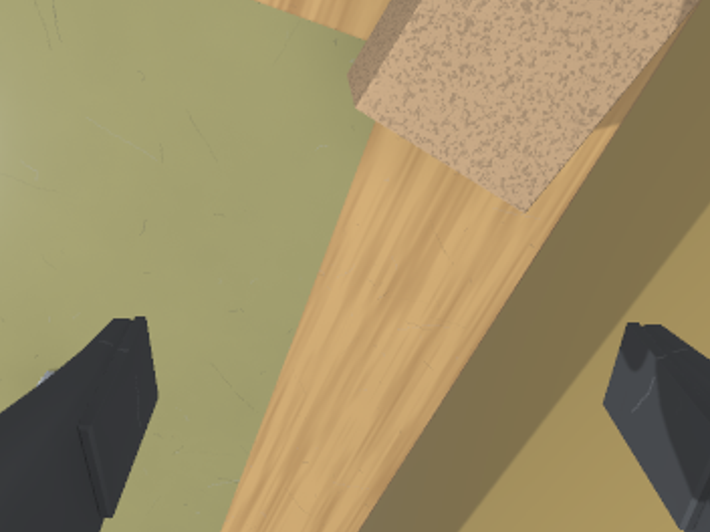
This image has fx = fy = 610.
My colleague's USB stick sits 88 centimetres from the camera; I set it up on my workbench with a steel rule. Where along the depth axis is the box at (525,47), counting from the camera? 20.2 centimetres
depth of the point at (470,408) 97.1 centimetres
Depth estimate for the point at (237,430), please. 35.2 centimetres
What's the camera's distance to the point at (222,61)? 26.2 centimetres
